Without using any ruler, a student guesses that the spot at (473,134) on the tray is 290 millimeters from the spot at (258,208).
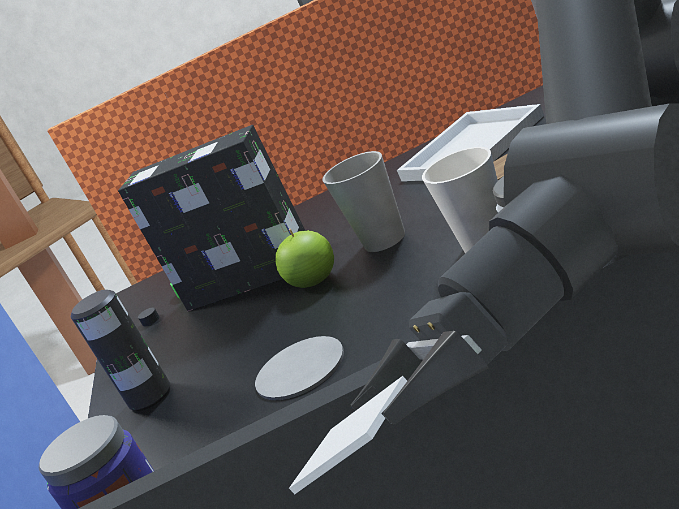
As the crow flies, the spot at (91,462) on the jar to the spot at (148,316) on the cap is 507 millimeters.
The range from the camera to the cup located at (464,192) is 932 millimeters.
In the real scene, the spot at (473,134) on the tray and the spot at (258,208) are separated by 378 millimeters, point to point.
